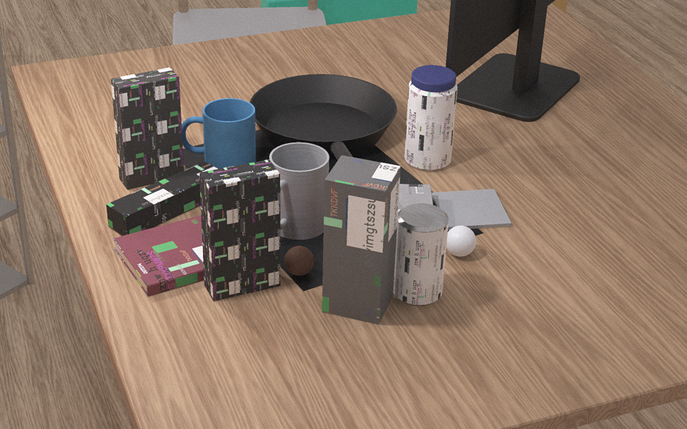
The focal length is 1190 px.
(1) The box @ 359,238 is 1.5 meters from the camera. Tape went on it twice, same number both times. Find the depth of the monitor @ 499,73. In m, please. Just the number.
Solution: 2.19
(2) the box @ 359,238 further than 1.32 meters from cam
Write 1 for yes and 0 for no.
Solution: 1
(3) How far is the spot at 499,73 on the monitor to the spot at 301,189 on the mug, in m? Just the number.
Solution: 0.66
